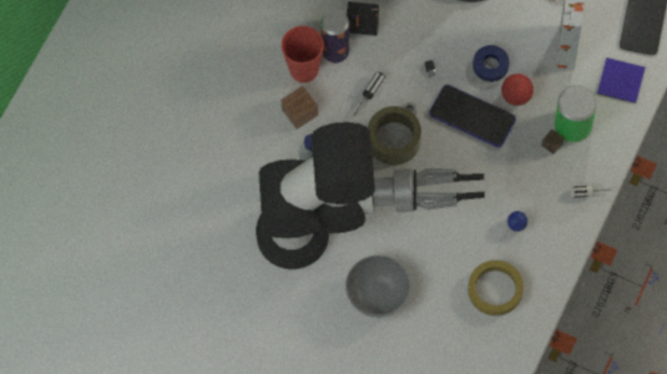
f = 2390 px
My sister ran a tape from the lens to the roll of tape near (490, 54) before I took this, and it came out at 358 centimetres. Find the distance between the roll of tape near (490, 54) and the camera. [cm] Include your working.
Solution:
Depth ≈ 358.0 cm (your figure)
Answer: 358.0 cm
